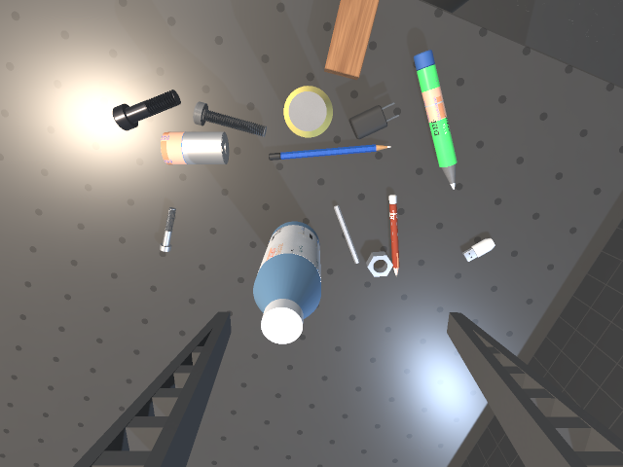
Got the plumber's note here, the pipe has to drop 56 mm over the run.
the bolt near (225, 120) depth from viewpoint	372 mm
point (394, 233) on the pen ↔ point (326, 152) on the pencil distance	119 mm
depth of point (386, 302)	450 mm
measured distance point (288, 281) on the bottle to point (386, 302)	202 mm
